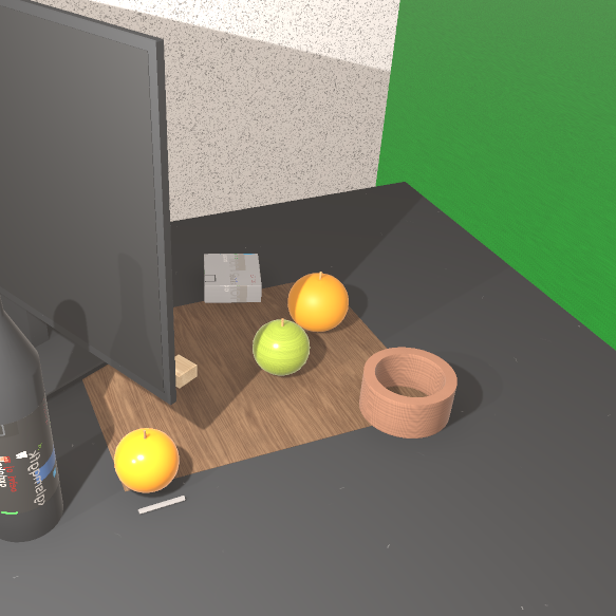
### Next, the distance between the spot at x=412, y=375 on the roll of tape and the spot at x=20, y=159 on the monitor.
About 49.4 cm

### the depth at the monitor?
About 79.6 cm

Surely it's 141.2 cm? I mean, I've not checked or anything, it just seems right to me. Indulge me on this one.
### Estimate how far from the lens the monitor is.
About 79.6 cm

